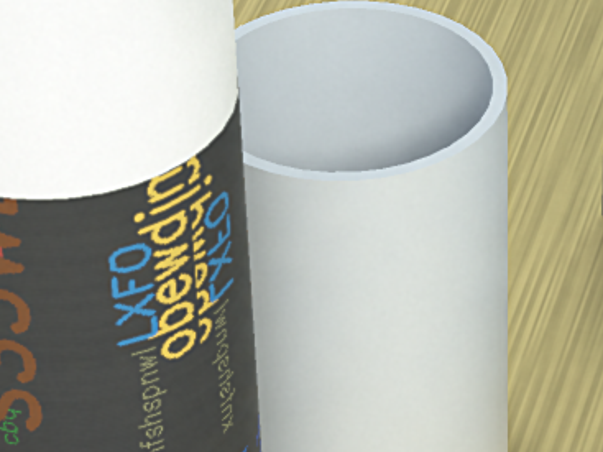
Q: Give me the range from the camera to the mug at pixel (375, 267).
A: 0.651 m
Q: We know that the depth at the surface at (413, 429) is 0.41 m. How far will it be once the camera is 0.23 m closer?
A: 0.18 m
